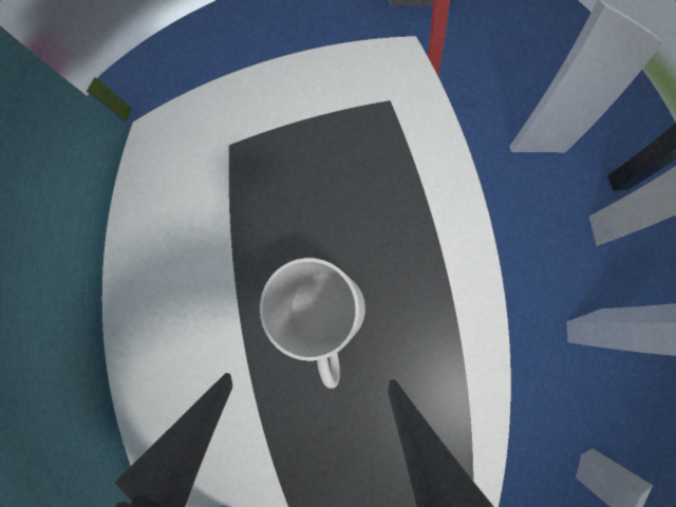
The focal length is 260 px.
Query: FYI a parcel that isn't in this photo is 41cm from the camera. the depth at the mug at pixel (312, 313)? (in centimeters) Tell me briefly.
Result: Relative to the camera, the mug at pixel (312, 313) sits at a depth of 30cm.
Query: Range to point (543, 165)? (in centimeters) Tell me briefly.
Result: Along the camera's viewing axis, point (543, 165) is 119.6cm out.
